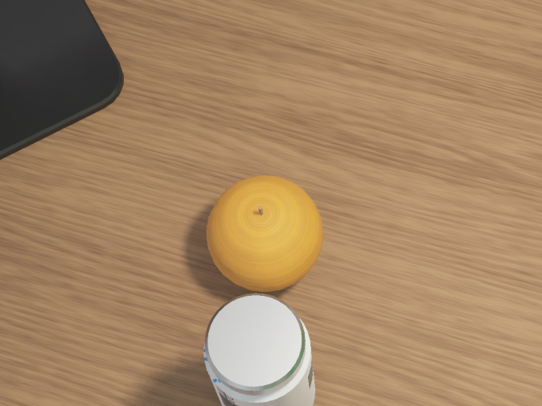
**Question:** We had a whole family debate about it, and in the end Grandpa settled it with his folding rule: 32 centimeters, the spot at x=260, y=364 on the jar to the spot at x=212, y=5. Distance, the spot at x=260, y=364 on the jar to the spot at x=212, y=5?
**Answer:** 32 centimeters.

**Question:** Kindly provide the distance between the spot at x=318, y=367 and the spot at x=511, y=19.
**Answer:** Roughly 28.2 centimeters.

